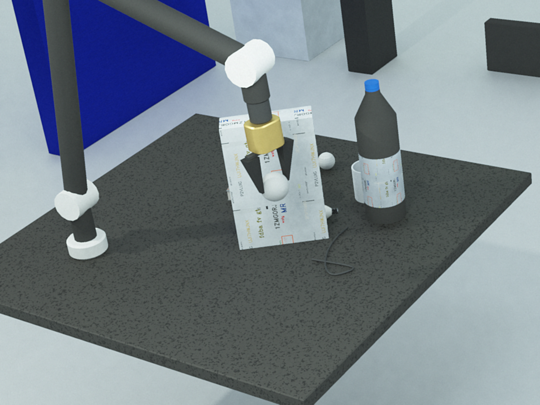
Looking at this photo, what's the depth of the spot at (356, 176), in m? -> 2.8 m
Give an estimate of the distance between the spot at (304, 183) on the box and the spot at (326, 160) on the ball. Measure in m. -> 0.3 m
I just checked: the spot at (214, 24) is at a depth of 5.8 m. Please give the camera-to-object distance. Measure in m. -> 5.8 m
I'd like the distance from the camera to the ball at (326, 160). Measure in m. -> 3 m
